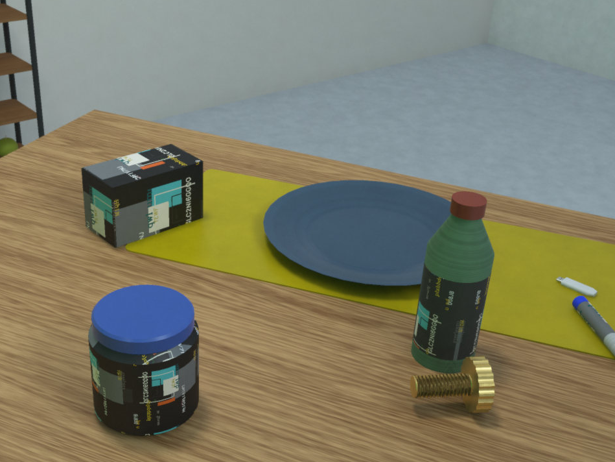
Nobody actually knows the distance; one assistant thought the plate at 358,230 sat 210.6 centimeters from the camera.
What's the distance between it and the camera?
Its depth is about 98.9 centimeters.

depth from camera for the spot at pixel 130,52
The depth is 341.2 centimeters.

